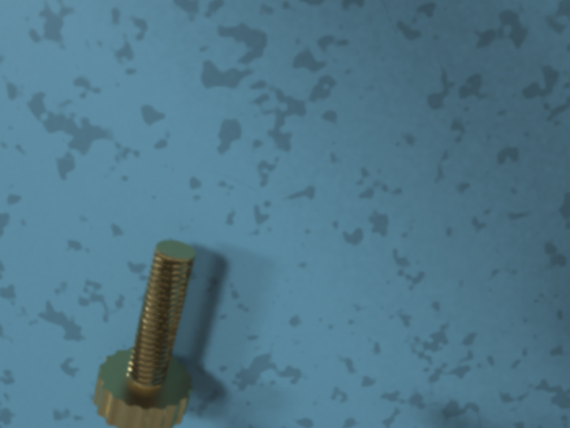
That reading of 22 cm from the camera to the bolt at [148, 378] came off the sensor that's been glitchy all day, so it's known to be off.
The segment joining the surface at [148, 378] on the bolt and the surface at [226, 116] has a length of 7.9 cm.
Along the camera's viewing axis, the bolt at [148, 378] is 18.1 cm out.
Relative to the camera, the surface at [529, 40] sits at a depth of 17.1 cm.
